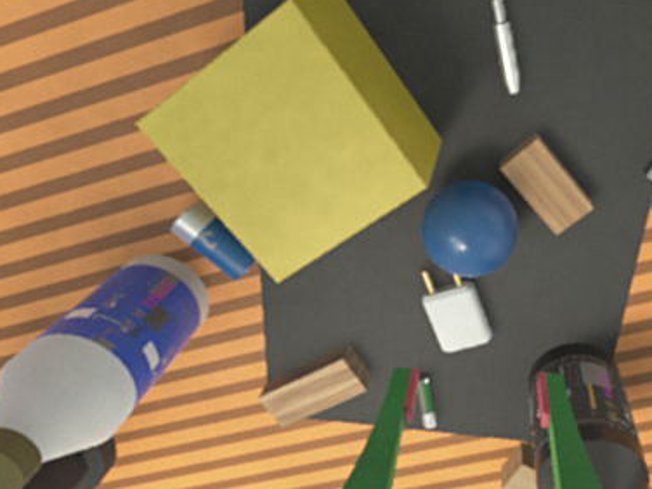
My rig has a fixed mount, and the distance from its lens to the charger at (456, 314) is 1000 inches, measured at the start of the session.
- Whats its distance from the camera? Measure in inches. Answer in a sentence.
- About 15.6 inches, going by the photo. Is 1000 inches a typo?
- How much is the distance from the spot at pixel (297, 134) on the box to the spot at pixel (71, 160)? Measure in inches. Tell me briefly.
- About 7.8 inches, straight-line.
